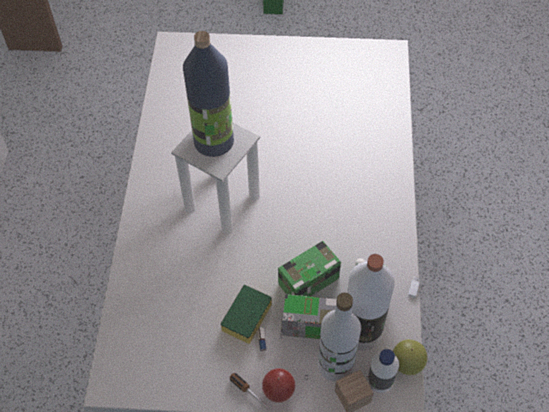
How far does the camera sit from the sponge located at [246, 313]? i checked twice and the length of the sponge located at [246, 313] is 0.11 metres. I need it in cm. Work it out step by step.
Actual span ≈ 11.0 cm, as given
Edge pixels: (233, 336), (259, 291)
Span in pixels = √((259 - 233)² + (336 - 291)²) = 52 px
Focal length ≈ 790 px
Distance = focal length · actual span / span in pixels = 790 · 11.0 / 52 = 167.1 cm
